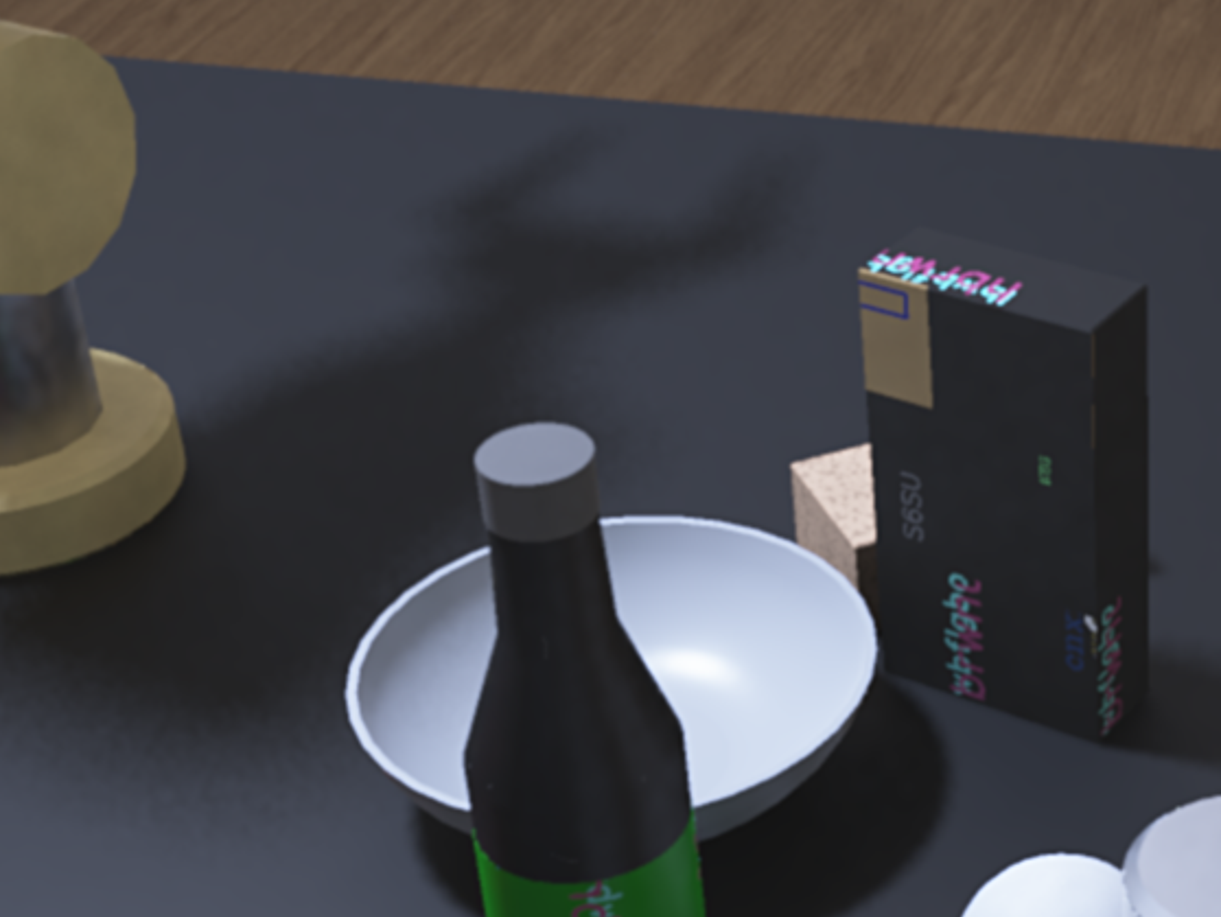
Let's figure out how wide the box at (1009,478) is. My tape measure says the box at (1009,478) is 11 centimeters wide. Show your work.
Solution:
Actual size ≈ 11.0 cm (your figure)
There's nothing to calculate: the width is 11.0 cm.
